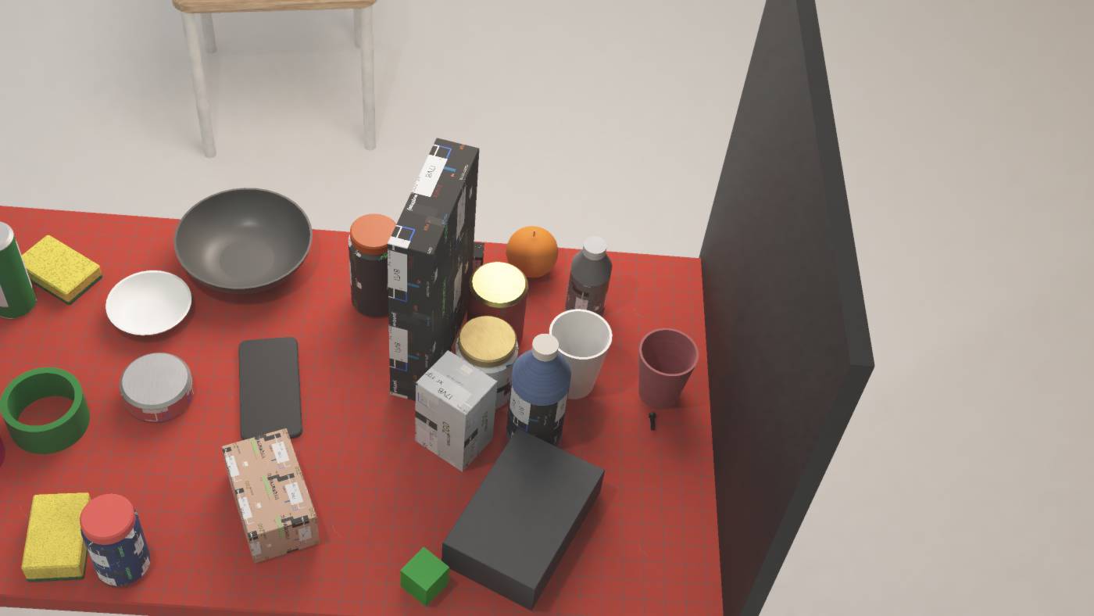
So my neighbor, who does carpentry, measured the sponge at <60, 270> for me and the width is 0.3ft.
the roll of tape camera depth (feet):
7.2
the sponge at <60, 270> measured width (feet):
0.3
